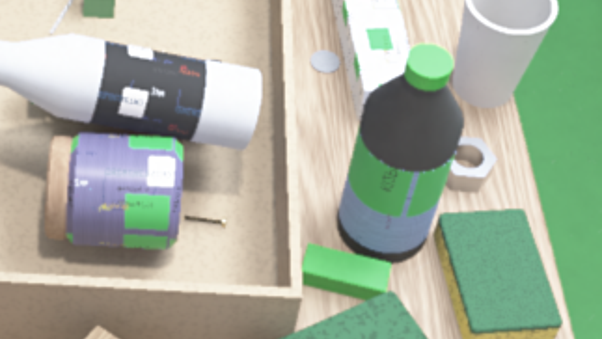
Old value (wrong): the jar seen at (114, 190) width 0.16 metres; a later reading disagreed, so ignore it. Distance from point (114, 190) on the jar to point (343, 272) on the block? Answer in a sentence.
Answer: Measured point to point, point (343, 272) on the block and point (114, 190) on the jar are 0.178 metres apart.
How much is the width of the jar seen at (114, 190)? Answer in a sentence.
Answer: Width-wise, the jar seen at (114, 190) comes in at 0.092 metres.
